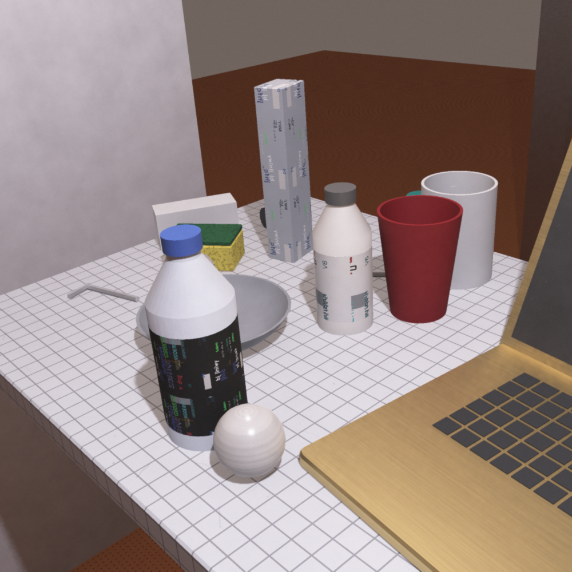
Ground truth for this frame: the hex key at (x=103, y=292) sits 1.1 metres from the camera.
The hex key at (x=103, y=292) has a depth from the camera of 1.1 metres.
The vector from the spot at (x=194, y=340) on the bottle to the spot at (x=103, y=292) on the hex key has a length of 0.45 metres.
